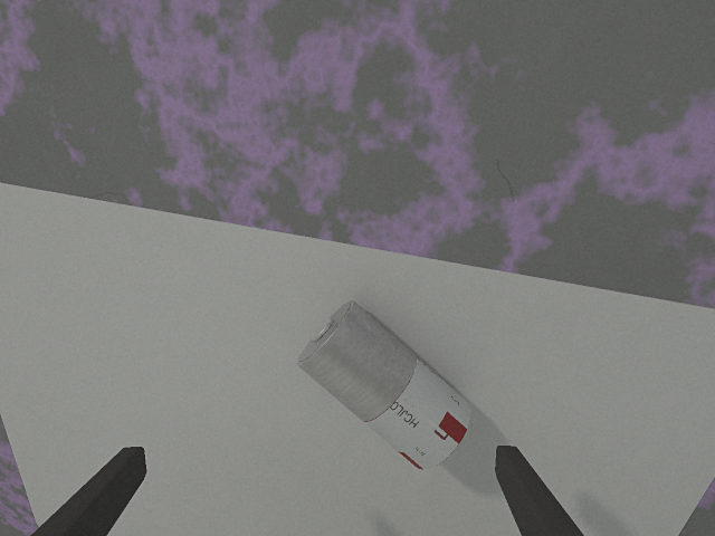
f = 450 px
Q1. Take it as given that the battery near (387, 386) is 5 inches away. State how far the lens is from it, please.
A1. 5 inches

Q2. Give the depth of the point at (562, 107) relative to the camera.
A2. Approximately 4.3 inches

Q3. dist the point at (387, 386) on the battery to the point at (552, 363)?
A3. Approximately 2.1 inches

